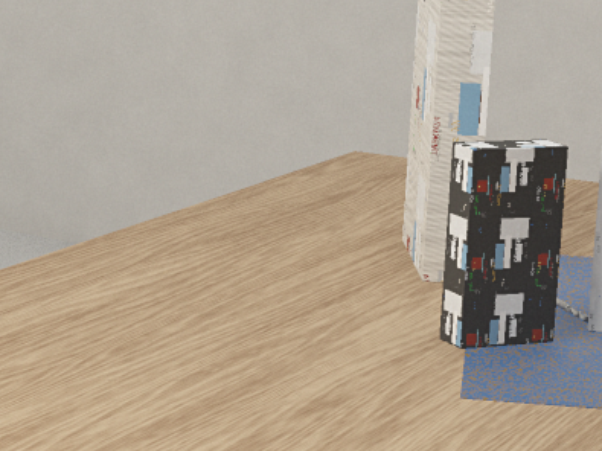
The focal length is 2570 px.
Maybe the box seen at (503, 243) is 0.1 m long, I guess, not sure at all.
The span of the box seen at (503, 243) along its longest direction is 0.2 m.
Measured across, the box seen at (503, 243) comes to 0.1 m.
